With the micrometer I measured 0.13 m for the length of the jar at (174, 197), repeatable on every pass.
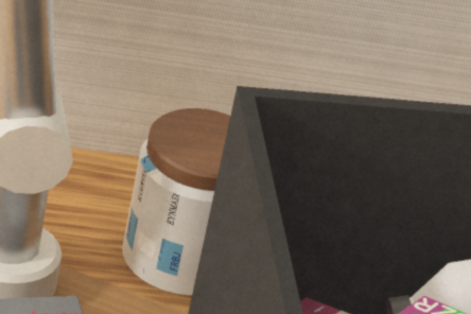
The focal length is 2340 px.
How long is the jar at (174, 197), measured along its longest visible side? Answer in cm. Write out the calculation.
Real span = 13.0 cm (as stated)
There's nothing to calculate: the length is 13.0 cm.
